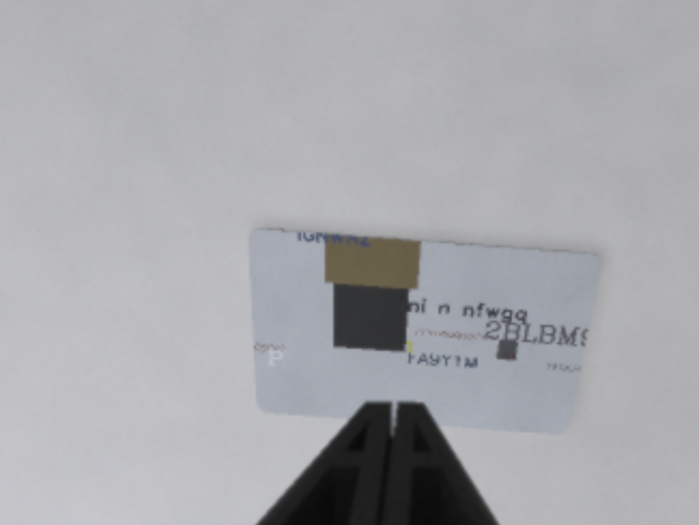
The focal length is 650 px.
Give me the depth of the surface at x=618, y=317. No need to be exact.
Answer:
0.16 m
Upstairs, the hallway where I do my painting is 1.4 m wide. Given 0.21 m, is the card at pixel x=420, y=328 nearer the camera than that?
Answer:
Yes
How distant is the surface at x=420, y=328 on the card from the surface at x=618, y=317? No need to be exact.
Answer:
0.05 m
